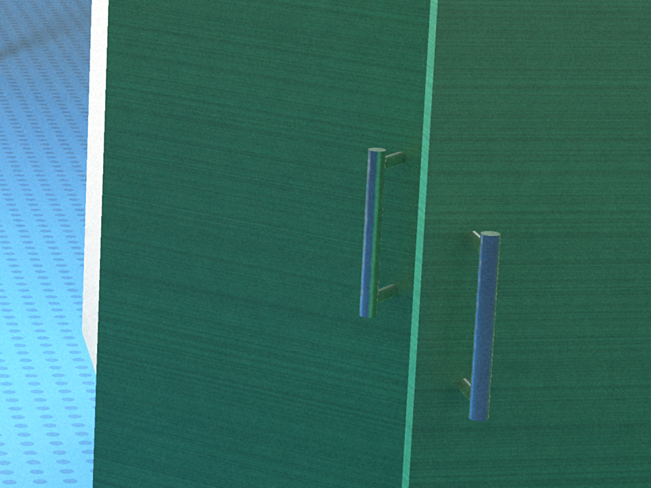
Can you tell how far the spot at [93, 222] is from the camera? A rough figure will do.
About 2.6 meters.
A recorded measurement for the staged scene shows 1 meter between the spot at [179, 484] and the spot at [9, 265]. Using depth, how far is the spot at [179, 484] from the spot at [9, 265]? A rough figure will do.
1 meter.
